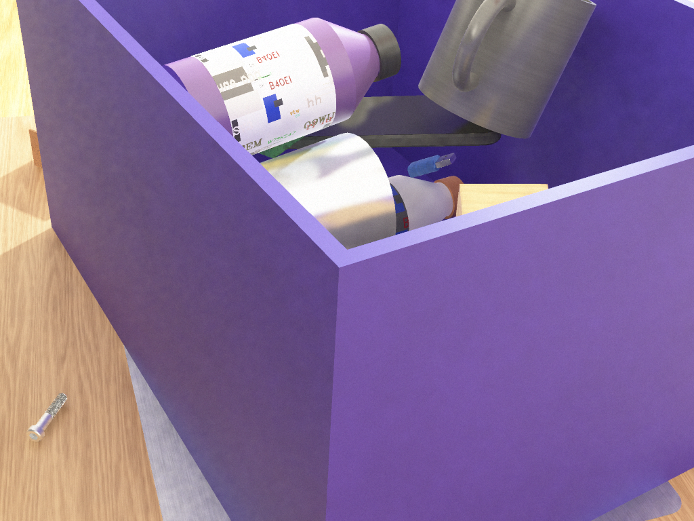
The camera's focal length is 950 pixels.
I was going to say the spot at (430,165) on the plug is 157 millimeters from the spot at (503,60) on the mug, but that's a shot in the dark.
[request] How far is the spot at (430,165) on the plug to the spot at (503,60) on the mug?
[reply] Approximately 160 millimeters.
